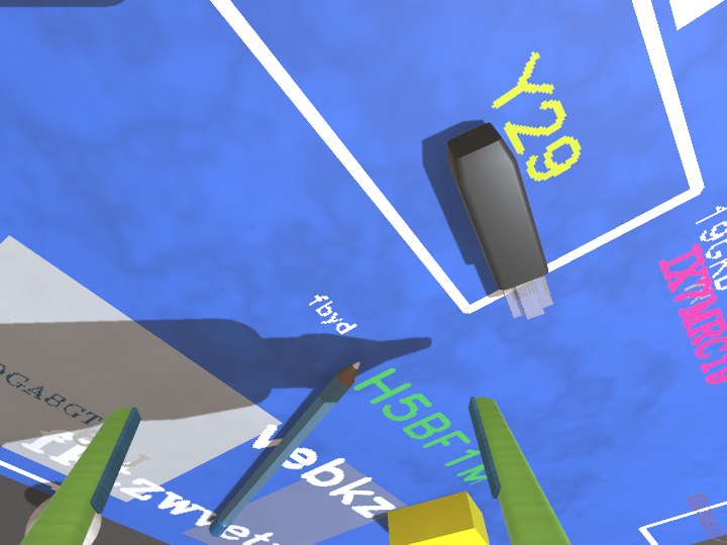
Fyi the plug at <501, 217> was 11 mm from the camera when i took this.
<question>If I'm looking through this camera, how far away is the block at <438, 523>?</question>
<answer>20.8cm.</answer>
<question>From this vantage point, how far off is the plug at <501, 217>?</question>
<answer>11 mm can't be right. It looks like about 10.7cm.</answer>
